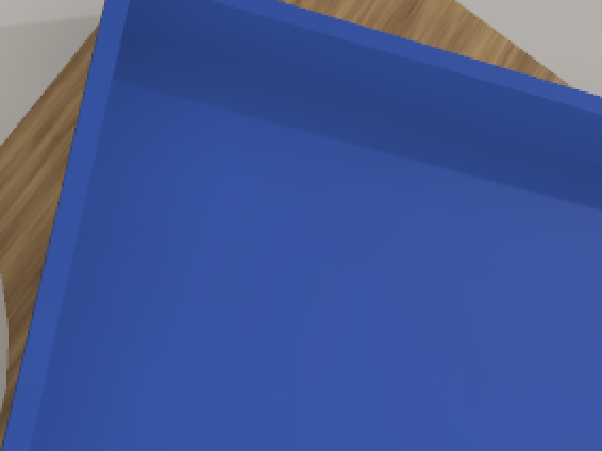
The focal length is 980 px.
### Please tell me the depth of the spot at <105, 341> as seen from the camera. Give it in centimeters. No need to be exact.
27 centimeters.

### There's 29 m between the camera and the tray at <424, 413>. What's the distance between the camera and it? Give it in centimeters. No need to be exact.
About 29 centimeters, going by the photo. Is 29 m a typo?

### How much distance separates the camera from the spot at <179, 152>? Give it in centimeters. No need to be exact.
29 centimeters.

